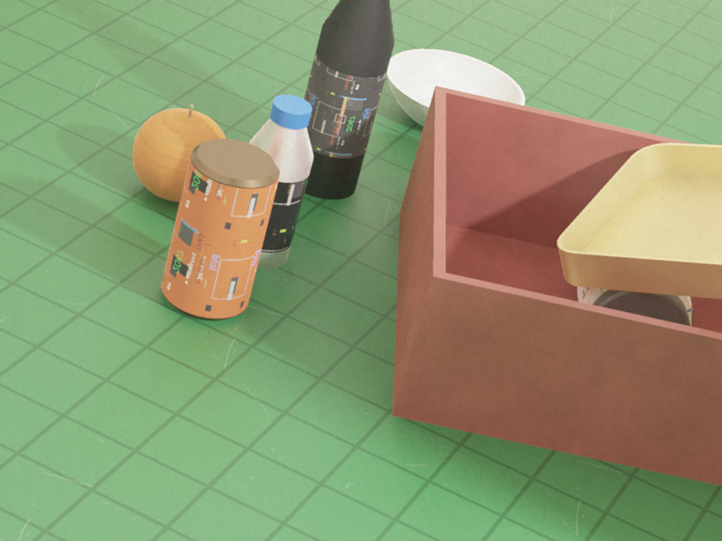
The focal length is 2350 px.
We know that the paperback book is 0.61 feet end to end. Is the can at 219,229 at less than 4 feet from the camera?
no

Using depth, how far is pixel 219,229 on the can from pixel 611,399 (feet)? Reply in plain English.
Looks like 1 foot.

